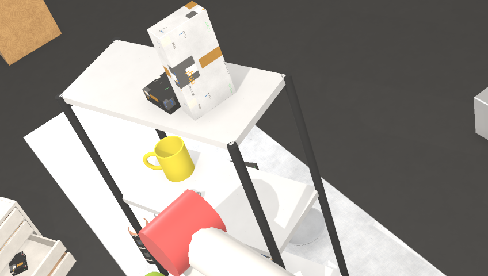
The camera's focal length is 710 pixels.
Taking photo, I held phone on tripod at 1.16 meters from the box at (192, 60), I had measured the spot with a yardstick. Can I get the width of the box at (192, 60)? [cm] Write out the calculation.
Distance = 116.0 cm, as given
Opposite edges: (166, 73), (220, 49)
Size in the image = √((220 − 166)² + (73 − 49)²) = 59 px
Real size = distance × size in the image ÷ focal length = 116.0 × 59 ÷ 710 = 9.6 cm
